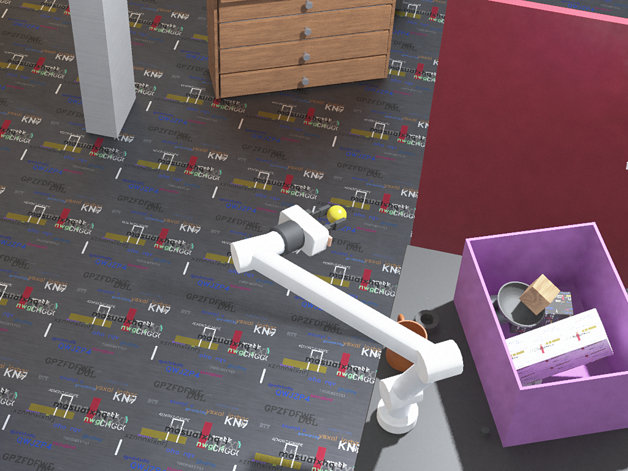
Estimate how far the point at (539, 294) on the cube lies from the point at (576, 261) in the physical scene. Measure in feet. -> 0.9 ft
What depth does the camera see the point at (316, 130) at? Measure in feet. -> 14.8 ft
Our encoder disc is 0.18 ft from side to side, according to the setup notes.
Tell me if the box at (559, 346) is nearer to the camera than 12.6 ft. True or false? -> True
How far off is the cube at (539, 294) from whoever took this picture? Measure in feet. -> 8.9 ft
